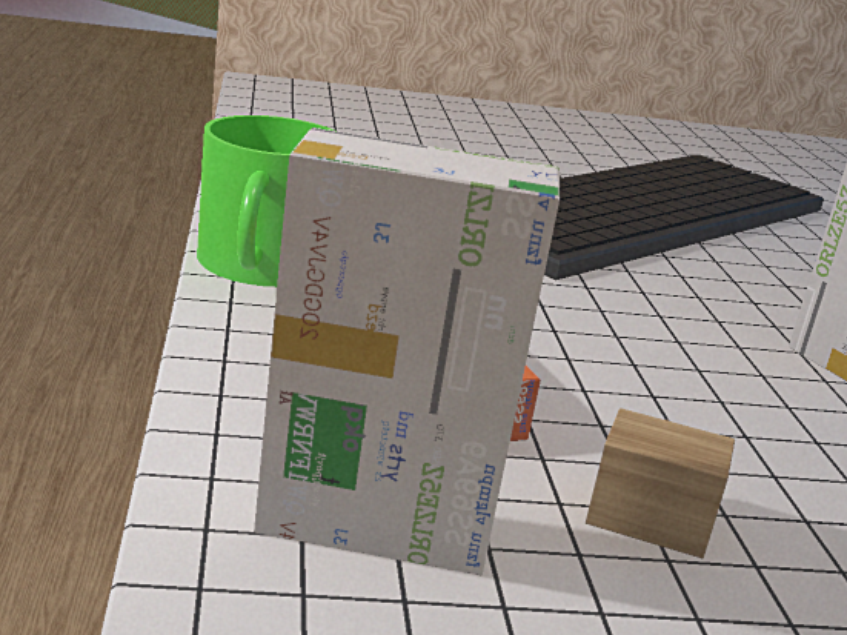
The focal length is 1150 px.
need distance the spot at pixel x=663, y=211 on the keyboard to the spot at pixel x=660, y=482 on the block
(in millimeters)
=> 442mm
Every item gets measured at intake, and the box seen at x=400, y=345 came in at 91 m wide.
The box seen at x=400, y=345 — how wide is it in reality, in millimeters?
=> About 91mm, going by the photo. Is 91 m a typo?
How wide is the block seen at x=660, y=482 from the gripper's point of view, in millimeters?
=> 50mm
